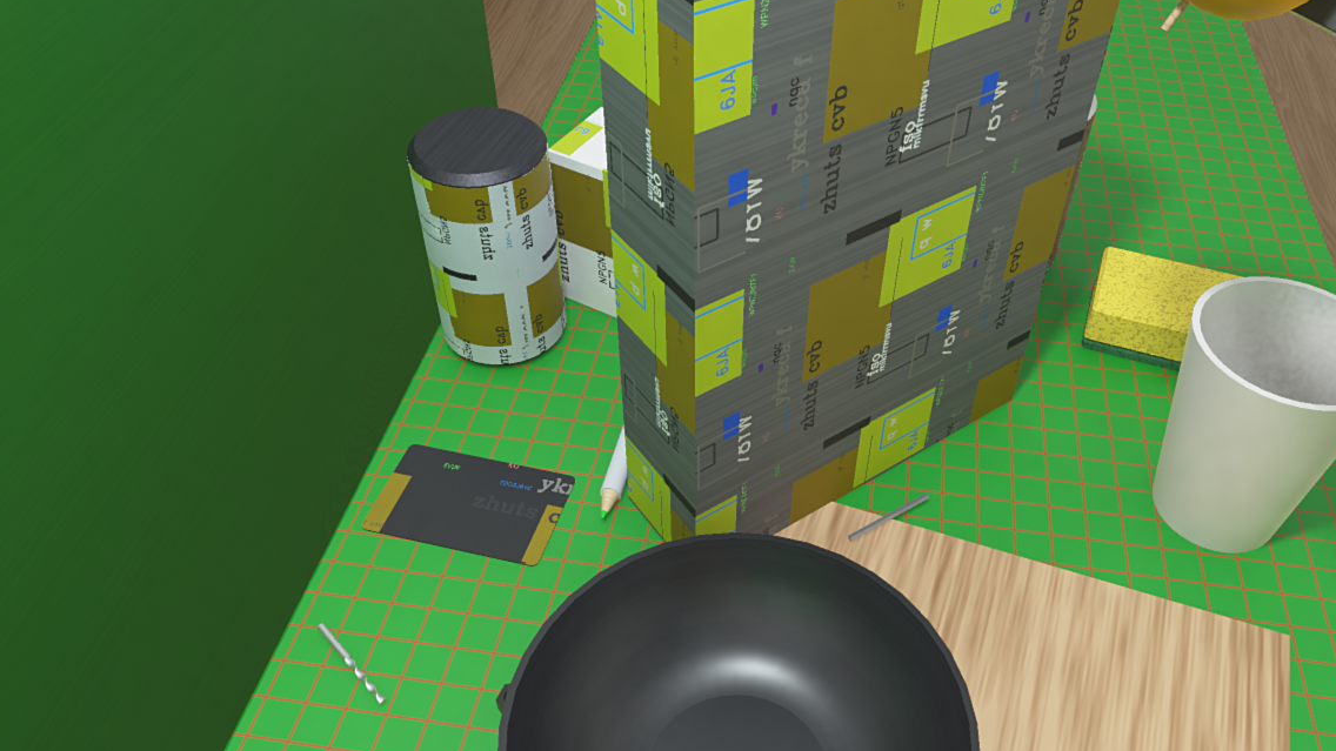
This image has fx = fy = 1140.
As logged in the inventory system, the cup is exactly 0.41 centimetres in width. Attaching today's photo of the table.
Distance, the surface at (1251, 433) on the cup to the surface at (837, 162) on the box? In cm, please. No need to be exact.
Around 21 centimetres
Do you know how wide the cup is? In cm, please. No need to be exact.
0.41 centimetres can't be right. It looks like about 7 centimetres.
